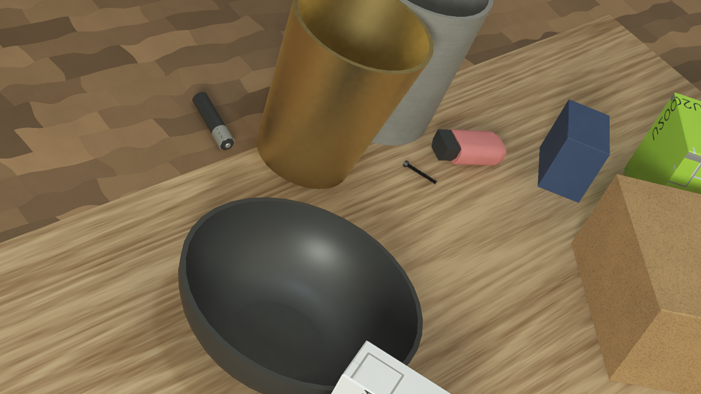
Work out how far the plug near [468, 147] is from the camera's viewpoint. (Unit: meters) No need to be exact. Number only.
1.01
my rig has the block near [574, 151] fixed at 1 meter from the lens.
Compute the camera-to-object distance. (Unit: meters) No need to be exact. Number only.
1
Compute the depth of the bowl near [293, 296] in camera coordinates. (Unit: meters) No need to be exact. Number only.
0.85
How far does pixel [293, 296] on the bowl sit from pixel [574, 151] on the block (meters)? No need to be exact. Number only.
0.25
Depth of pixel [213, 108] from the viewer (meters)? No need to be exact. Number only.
0.94
